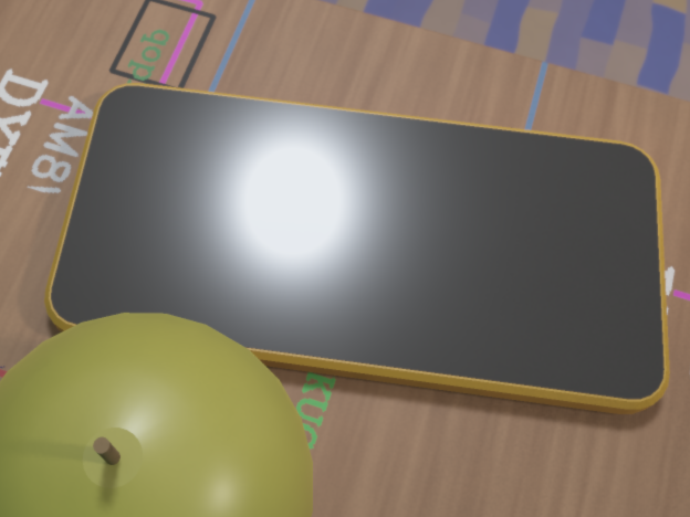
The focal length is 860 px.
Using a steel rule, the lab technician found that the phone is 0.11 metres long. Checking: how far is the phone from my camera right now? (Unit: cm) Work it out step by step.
Real span = 11.0 cm (your figure)
Opposite edges: (68, 202), (664, 283)
Apparent span = sqrt((664 - 68)^2 + (283 - 202)^2) = 601 px
Depth = focal length * real span / apparent span = 860 * 11.0 / 601 = 15.7 cm
